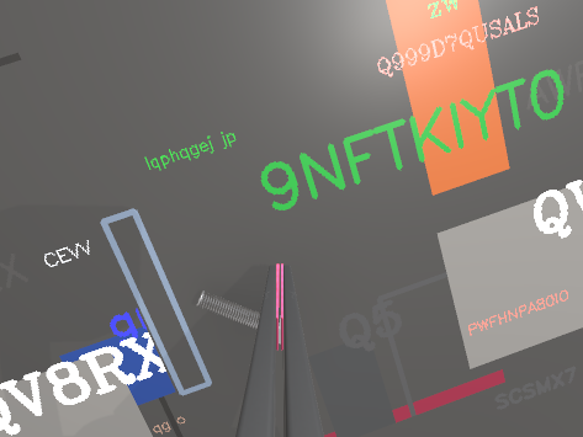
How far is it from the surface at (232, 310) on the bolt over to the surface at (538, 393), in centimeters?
14.4
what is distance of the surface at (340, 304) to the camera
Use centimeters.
13.8
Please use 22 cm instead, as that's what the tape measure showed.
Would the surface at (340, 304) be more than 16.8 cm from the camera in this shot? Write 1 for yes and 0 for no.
1
